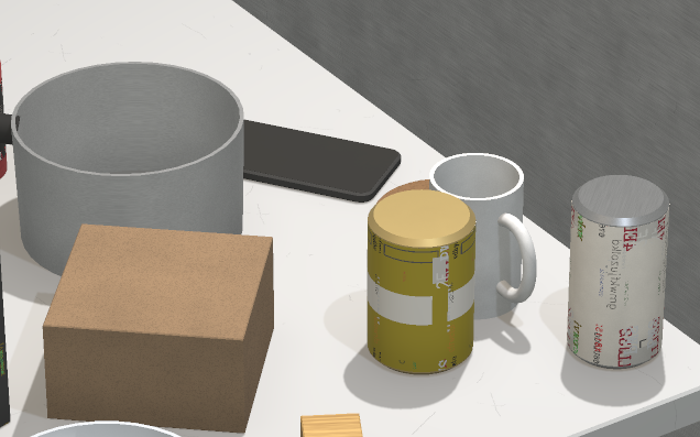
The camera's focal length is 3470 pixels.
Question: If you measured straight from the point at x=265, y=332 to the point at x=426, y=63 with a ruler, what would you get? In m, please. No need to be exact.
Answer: Estimated: 0.6 meters.

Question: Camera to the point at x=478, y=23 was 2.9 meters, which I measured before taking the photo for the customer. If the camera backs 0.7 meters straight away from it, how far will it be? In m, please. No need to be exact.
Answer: That would be 3.6 meters.

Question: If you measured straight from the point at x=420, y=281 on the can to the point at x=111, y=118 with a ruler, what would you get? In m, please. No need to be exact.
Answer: I get 0.4 meters.

